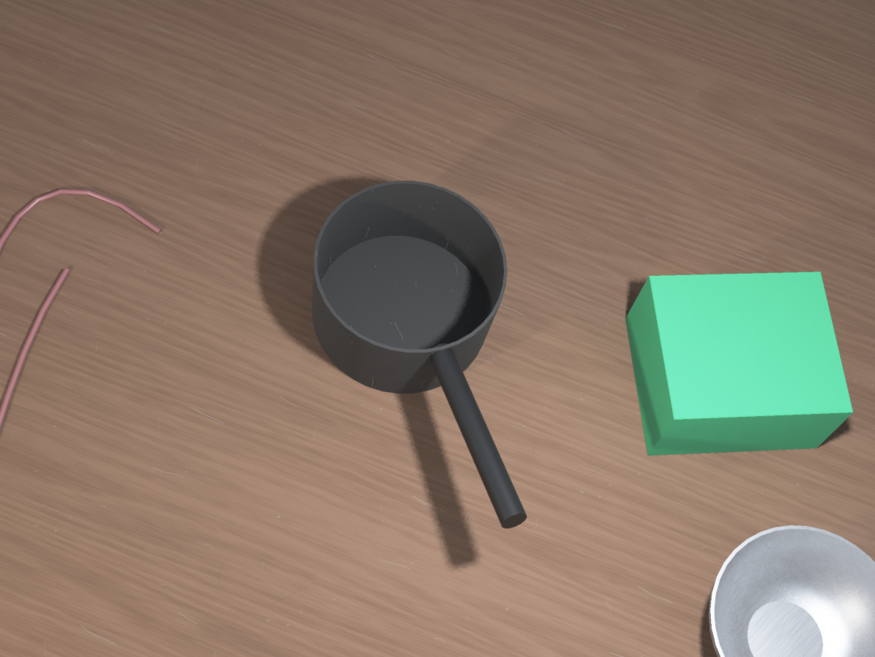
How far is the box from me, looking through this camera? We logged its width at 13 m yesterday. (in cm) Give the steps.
13 m can't be right, so I'll go by the picture.
Real span ≈ 18.5 cm
Endpoints: (633, 366), (840, 357)
Apparent span = sqrt((840 - 633)^2 + (366 - 357)^2) = 207 px
Focal length ≈ 1400 px
Depth = focal length * real span / apparent span = 1400 * 18.5 / 207 = 125.1 cm
